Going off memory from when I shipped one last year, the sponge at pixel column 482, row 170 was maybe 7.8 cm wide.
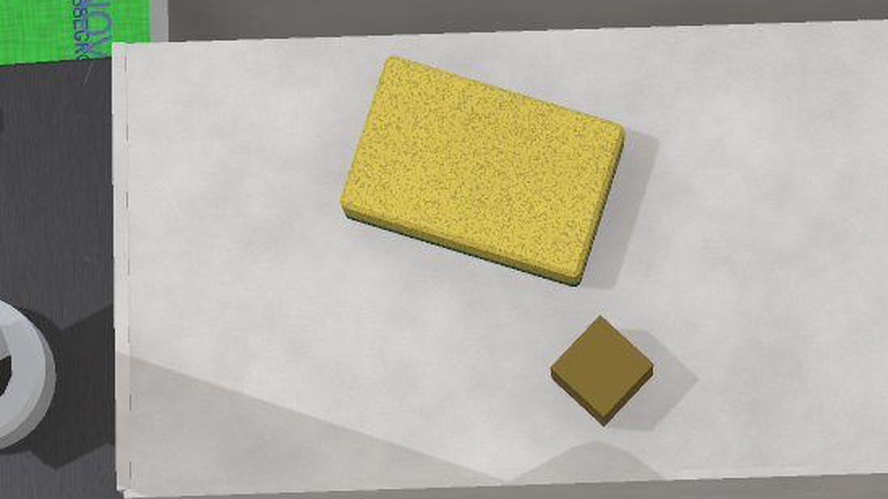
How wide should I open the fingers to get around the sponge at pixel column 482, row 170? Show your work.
Distance from the camera ≈ 118.1 cm
Edge pixels: (457, 252), (507, 89)
Size in pixels = √((507 − 457)² + (252 − 89)²) = 170 px
Focal length ≈ 2820 px
Real size = distance from the camera × size in pixels ÷ focal length = 118.1 × 170 ÷ 2820 = 7.1 cm
